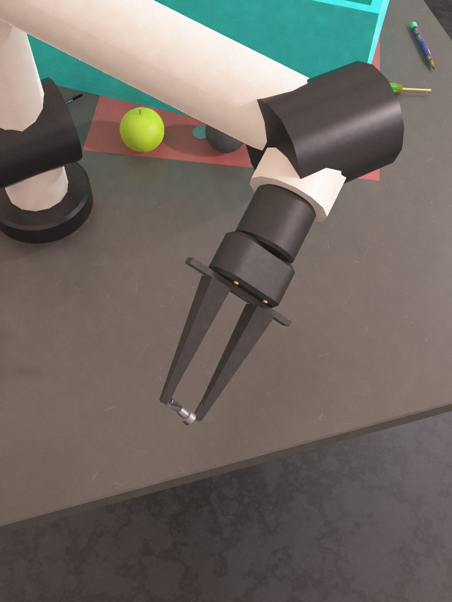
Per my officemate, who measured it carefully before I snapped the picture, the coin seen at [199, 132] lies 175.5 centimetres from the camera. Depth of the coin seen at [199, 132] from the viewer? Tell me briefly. The coin seen at [199, 132] is at a depth of 175.5 centimetres.
